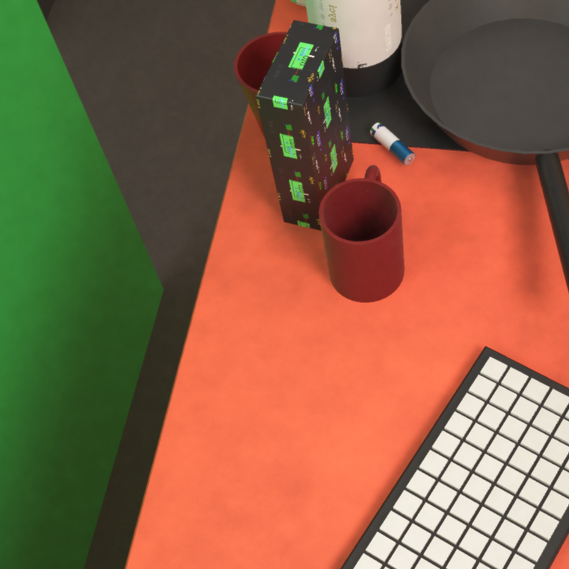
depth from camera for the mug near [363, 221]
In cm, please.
87.6cm
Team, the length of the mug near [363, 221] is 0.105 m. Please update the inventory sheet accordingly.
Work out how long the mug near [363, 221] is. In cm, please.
10.5cm
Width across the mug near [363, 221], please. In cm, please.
6.4cm
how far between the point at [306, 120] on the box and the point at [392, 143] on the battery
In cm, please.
16.6cm
